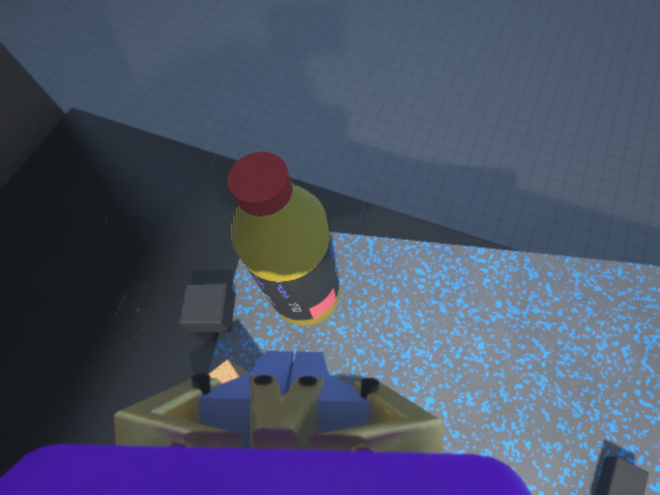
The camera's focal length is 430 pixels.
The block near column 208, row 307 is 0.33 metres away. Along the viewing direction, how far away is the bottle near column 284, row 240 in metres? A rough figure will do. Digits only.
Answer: 0.23
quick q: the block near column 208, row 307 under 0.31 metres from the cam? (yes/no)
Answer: no
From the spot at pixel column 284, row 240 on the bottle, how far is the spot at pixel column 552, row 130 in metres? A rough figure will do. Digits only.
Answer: 1.26
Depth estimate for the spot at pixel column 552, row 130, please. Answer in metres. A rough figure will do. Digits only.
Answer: 1.24
